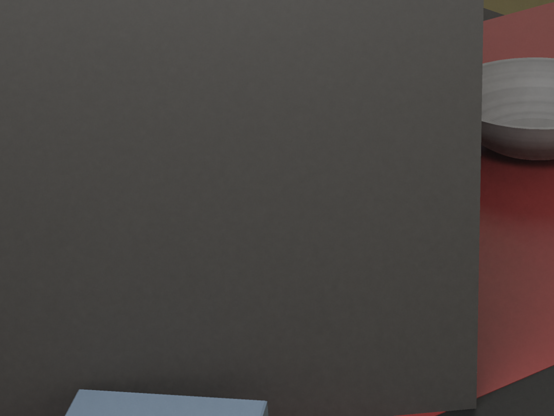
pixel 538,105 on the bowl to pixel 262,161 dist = 40 cm.
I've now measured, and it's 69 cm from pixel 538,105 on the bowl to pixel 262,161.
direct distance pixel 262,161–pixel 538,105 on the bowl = 69 cm.
